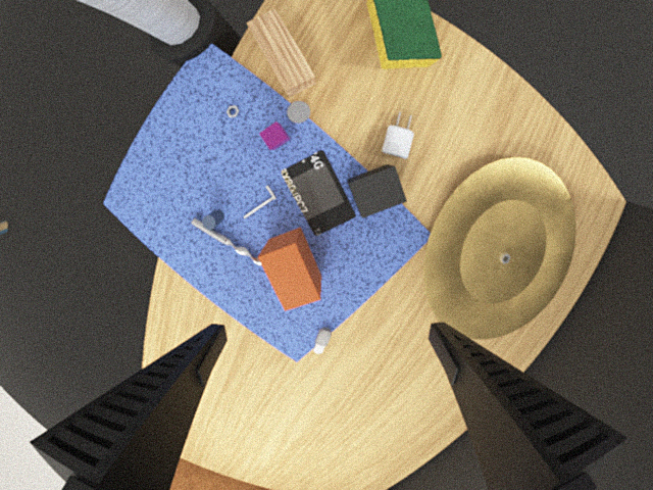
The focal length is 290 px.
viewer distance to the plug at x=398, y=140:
280 mm.
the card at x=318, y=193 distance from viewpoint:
317 mm.
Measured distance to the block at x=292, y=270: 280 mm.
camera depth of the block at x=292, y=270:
280 mm.
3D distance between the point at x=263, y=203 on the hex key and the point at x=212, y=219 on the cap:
60 mm.
